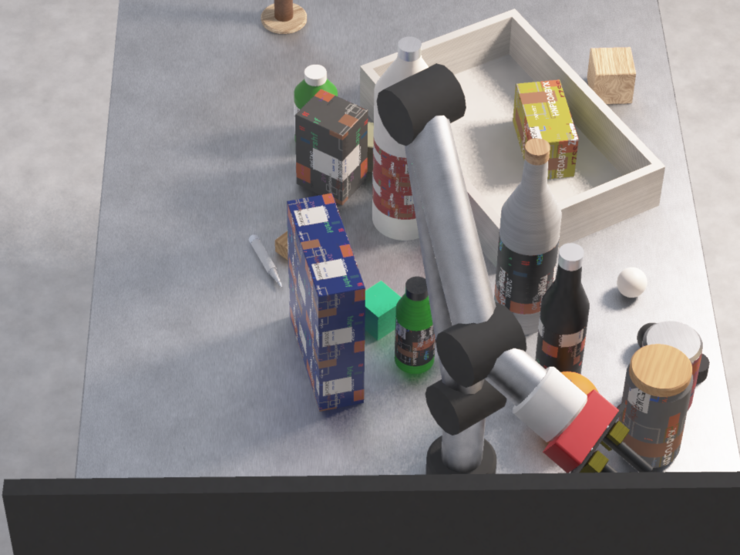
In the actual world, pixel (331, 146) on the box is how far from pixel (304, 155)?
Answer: 0.06 meters
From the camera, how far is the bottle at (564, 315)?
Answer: 2.56 meters
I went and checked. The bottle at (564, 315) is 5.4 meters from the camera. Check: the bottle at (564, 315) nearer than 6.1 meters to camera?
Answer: yes
